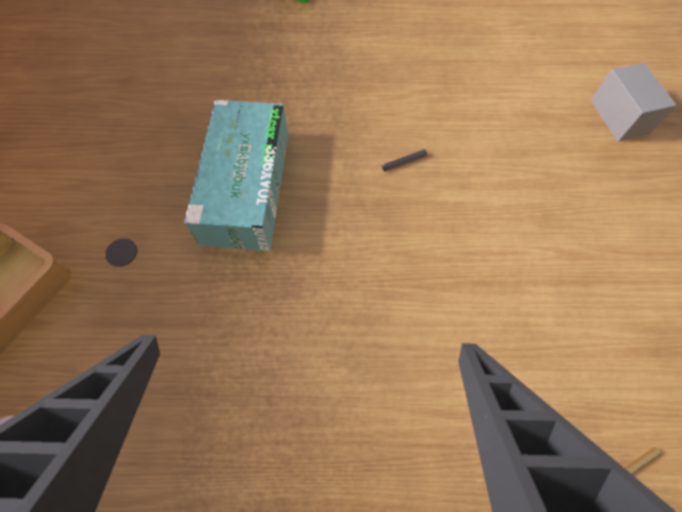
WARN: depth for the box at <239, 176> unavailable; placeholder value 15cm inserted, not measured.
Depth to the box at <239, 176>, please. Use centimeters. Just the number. 32.5
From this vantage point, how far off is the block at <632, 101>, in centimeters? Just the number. 36.1
